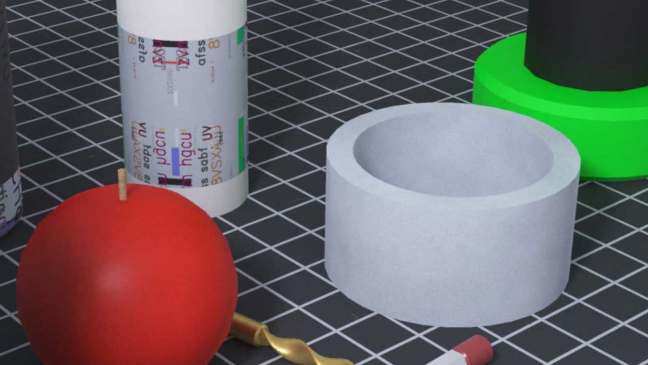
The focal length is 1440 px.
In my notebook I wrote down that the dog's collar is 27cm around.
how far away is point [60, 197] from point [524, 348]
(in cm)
Somewhere around 21.6cm.
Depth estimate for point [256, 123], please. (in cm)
About 68.6cm from the camera.
